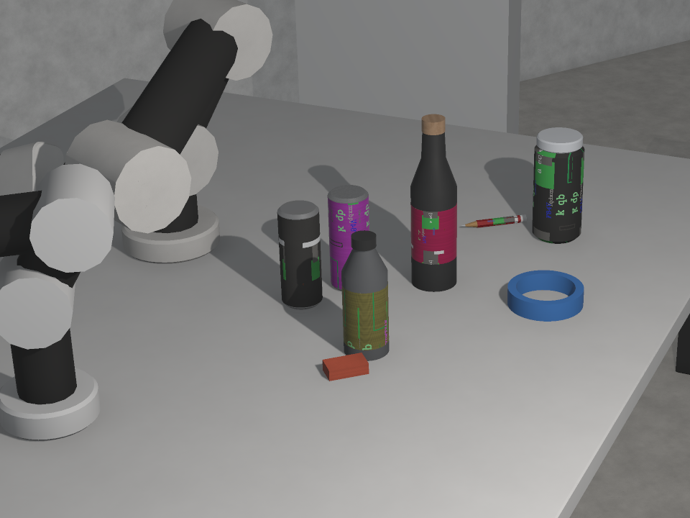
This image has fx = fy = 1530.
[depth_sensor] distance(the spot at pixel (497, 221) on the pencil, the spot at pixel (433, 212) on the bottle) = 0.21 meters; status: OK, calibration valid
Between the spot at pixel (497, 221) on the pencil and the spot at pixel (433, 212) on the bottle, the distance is 0.21 meters.
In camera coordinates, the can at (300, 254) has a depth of 1.65 meters.
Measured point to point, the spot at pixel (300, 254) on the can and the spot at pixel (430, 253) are 0.15 meters apart.
